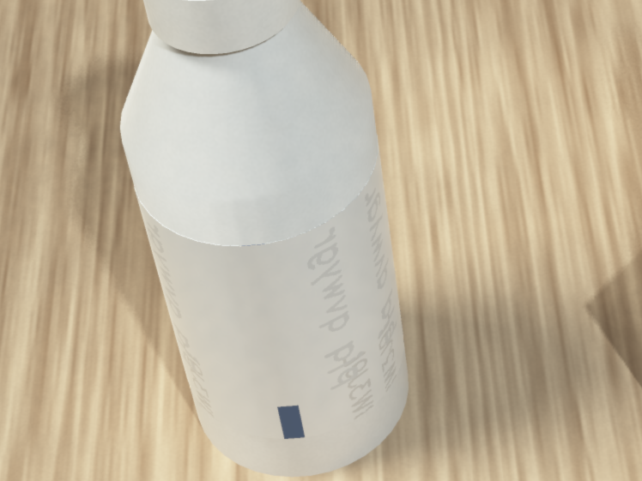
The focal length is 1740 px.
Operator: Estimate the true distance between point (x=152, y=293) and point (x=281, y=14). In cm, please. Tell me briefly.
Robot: About 14.2 centimeters apart.
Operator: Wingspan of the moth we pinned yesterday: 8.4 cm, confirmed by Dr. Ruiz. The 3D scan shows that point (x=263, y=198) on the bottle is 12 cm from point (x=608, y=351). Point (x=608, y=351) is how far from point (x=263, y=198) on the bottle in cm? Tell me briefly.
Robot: Straight line: 12 centimeters.
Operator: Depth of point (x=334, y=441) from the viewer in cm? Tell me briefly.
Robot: 39.9 centimeters.
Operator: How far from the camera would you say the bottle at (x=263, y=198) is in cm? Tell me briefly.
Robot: That's 33.9 centimeters.
